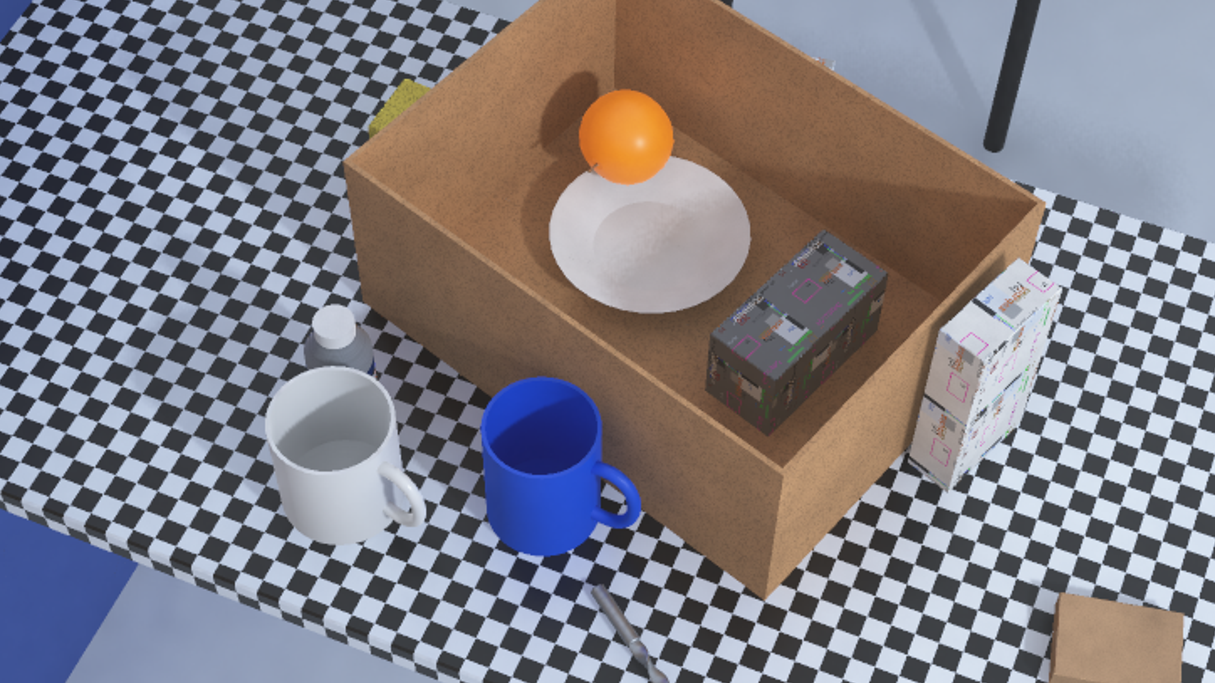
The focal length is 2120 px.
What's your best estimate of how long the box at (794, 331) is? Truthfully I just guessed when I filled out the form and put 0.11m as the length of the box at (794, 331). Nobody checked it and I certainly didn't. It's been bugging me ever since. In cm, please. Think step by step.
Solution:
Distance ≈ 157.9 cm
Endpoints: (724, 401), (866, 259)
Size in pixels = sqrt((866 - 724)^2 + (401 - 259)^2) = 201 px
True size = distance * size in pixels / focal length = 157.9 * 201 / 2120 = 15.0 cm
